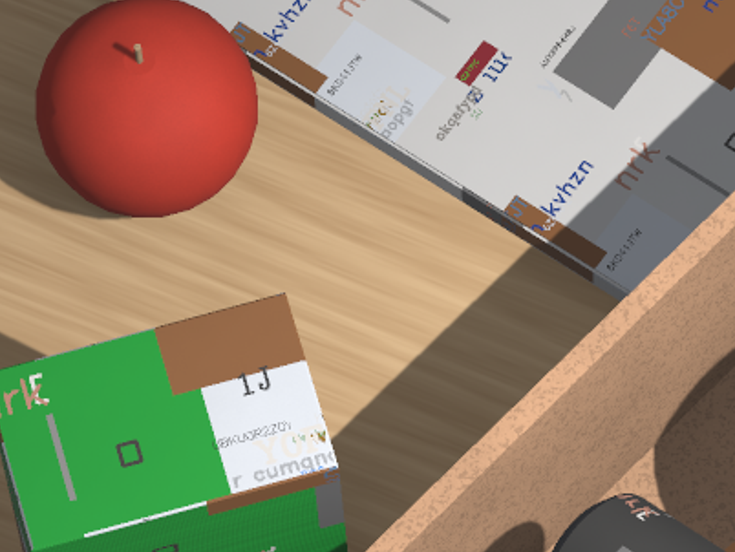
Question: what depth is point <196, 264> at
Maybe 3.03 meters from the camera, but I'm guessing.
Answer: The camera sees point <196, 264> at a depth of 2.27 meters.

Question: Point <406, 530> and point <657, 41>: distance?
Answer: The 3D distance between point <406, 530> and point <657, 41> comes to 0.27 meters.

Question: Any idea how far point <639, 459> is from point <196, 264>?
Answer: The Euclidean distance from point <639, 459> to point <196, 264> measures 0.17 meters.

